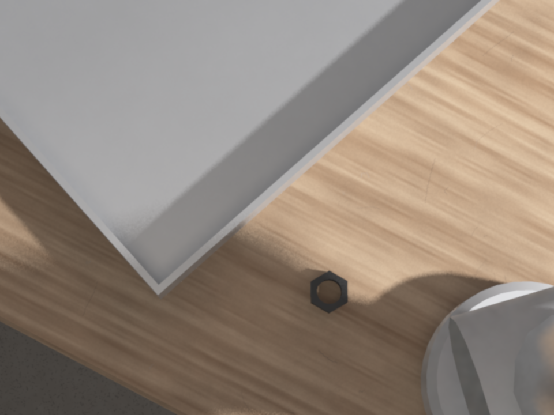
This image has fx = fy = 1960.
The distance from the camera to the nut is 85.6 cm.
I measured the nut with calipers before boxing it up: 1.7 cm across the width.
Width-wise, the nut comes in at 1.7 cm.
